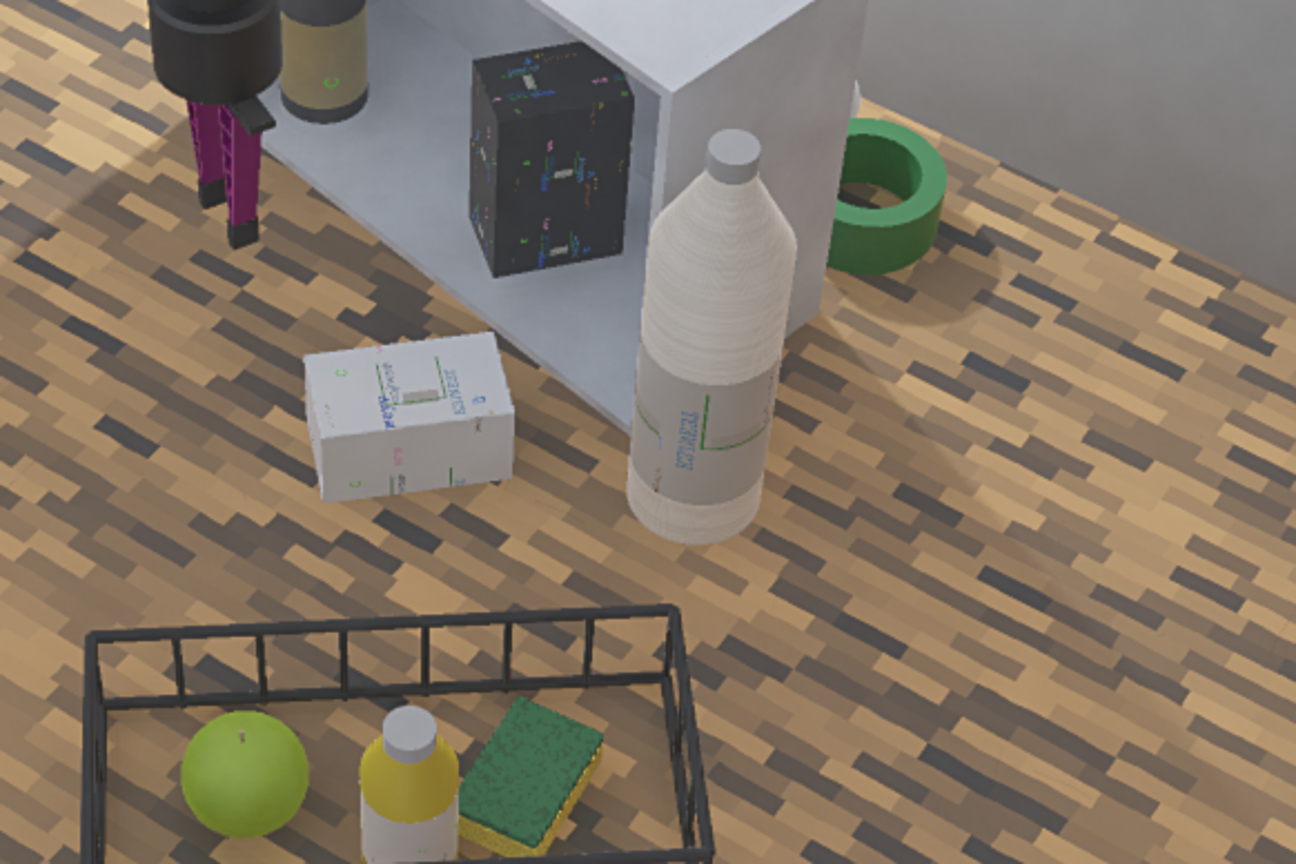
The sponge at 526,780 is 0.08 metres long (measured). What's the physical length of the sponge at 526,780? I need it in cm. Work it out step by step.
Real size = 8.0 cm (from the question)
So the length is 8.0 cm.
